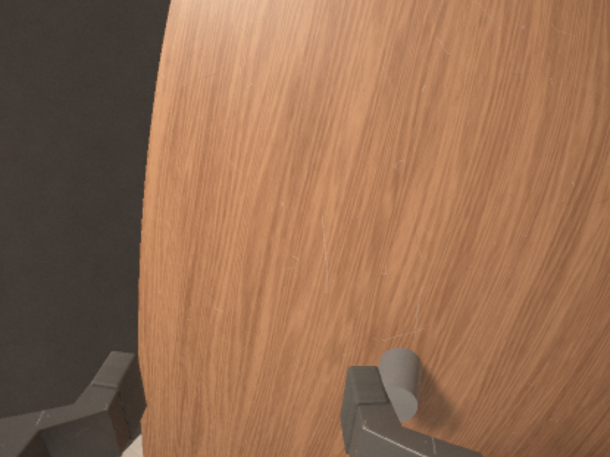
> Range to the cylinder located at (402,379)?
I'd say 242 mm.
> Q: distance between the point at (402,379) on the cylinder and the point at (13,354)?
Around 589 mm, point to point.
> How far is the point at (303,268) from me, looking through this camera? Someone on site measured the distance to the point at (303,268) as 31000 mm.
I think there's been a mix-up: it looks like 283 mm, not 31000 mm.
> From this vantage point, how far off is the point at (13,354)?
Around 492 mm.
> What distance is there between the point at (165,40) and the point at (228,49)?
Close to 56 mm.
